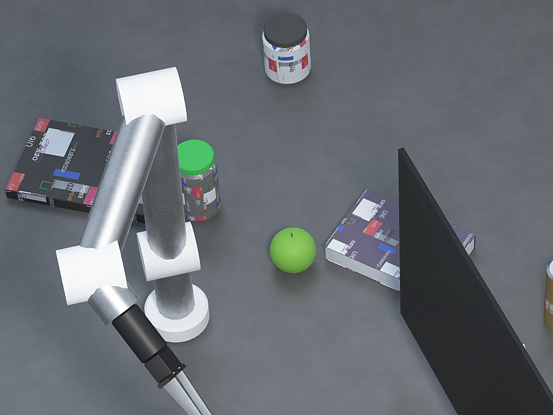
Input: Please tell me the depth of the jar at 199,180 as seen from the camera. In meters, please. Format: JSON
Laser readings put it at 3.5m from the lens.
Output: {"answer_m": 3.5}
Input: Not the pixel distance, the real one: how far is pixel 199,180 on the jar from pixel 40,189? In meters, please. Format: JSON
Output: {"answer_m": 0.29}
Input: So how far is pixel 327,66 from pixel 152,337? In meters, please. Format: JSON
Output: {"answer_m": 1.01}
